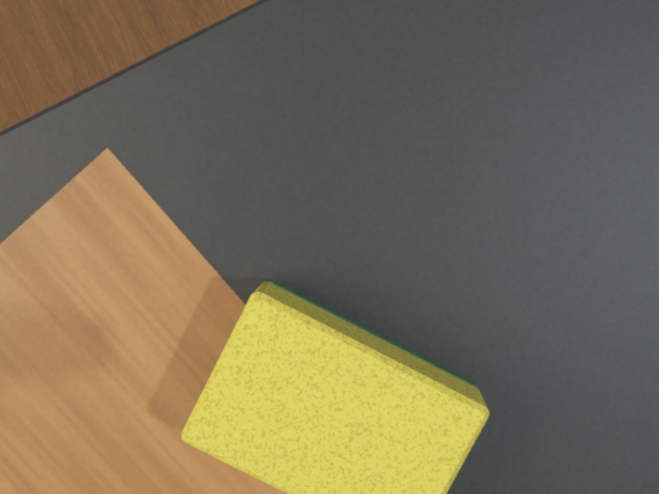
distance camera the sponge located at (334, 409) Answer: Roughly 0.27 meters
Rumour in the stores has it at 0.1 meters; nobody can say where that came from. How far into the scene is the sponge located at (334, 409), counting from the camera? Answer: Roughly 0.27 meters
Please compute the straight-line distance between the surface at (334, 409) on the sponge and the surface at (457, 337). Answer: Roughly 0.06 meters
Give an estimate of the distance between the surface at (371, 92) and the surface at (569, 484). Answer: Roughly 0.17 meters
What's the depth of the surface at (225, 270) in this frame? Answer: Roughly 0.3 meters
